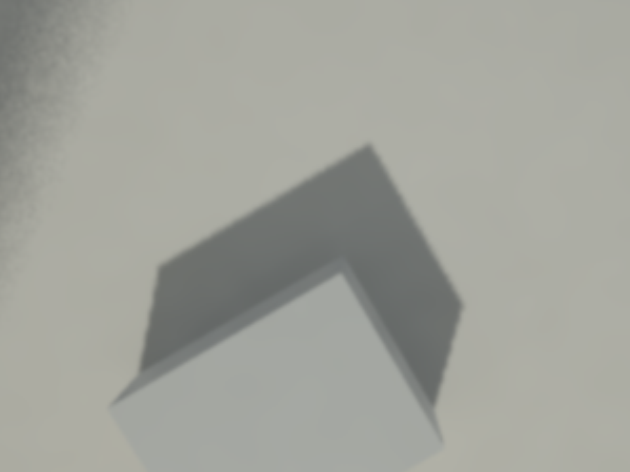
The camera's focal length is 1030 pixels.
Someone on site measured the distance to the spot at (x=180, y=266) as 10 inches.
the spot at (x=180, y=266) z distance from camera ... 10 inches.
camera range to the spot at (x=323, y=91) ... 9.8 inches.
